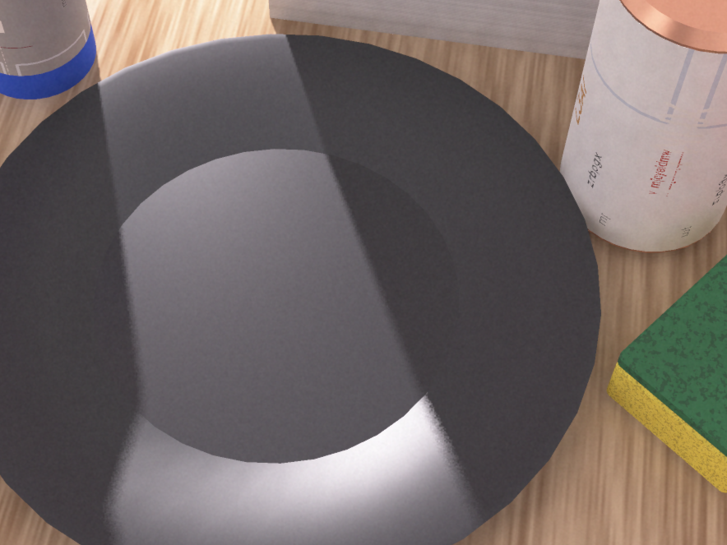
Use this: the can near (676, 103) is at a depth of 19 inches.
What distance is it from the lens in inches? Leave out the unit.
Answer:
19
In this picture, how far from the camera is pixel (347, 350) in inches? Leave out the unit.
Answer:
21
